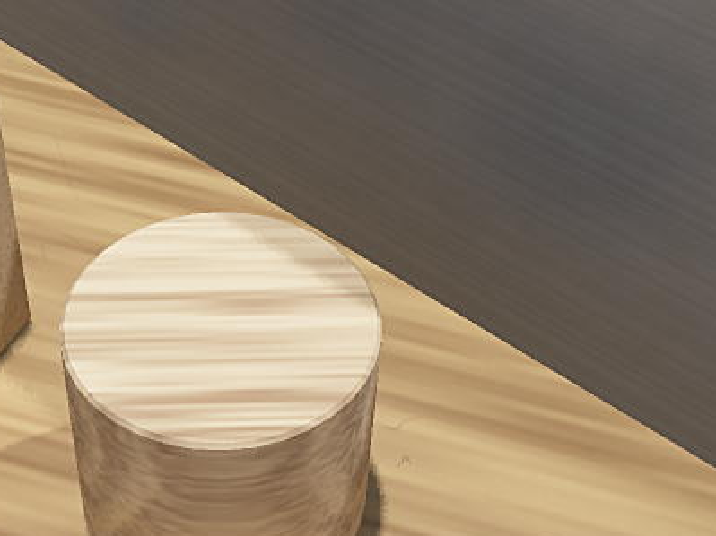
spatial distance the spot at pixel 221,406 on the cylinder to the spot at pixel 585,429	8.4 centimeters.
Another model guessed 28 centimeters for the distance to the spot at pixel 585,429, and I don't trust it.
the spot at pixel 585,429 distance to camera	26.8 centimeters.
